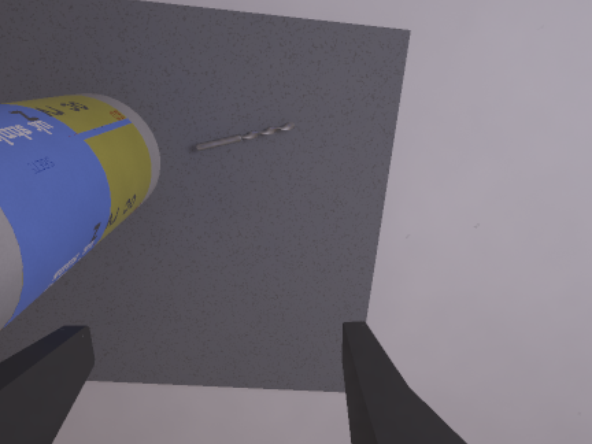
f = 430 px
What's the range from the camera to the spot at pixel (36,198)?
12.6cm
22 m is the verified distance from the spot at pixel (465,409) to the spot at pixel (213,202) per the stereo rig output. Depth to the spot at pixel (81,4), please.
20.6cm
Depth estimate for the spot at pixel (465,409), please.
29.1cm
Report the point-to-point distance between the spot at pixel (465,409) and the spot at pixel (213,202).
22 m can't be right. It looks like about 21.9cm.
